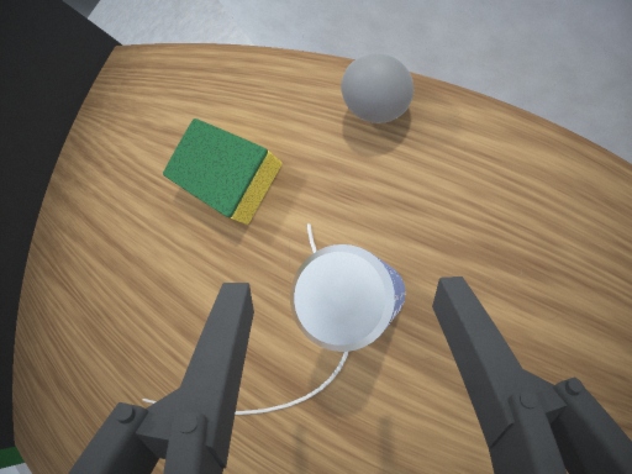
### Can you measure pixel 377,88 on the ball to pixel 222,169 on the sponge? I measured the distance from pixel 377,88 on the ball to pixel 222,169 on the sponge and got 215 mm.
215 mm

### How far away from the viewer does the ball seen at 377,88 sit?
317 mm

